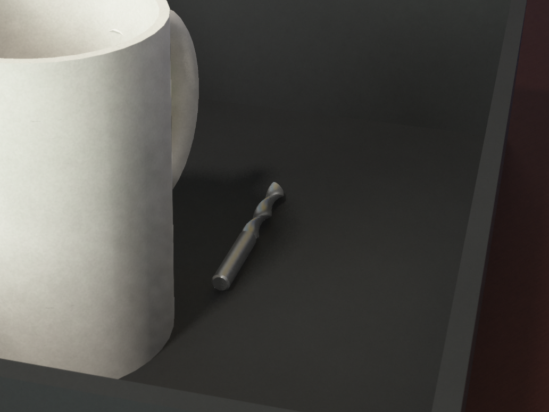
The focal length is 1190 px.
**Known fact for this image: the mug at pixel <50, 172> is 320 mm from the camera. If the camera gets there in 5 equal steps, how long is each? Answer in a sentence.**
That comes to 64 mm.

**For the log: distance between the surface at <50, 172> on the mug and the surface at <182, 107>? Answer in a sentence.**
The surface at <50, 172> on the mug and the surface at <182, 107> are 97 mm apart.

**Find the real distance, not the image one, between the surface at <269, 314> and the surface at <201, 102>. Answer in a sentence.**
The straight-line distance between the surface at <269, 314> and the surface at <201, 102> is 168 mm.

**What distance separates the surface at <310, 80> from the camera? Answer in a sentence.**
Relative to the camera, the surface at <310, 80> sits at a depth of 524 mm.

